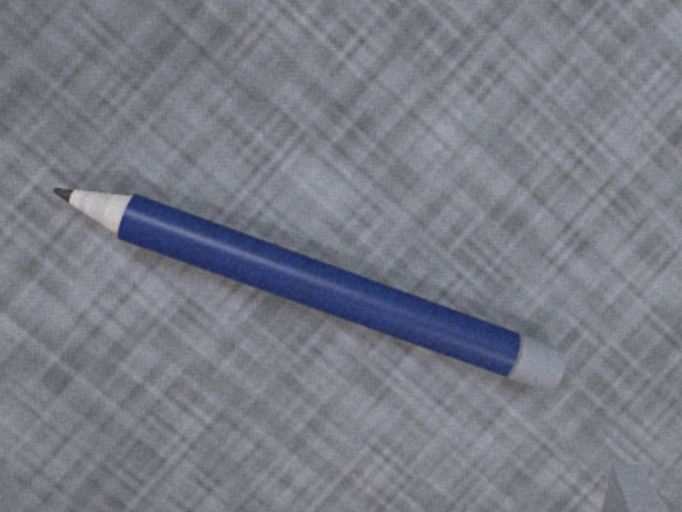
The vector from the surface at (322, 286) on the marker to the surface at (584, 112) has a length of 9 centimetres.
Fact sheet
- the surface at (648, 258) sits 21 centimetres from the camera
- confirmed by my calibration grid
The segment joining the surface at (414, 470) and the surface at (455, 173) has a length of 8 centimetres.
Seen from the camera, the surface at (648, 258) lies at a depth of 21 centimetres.
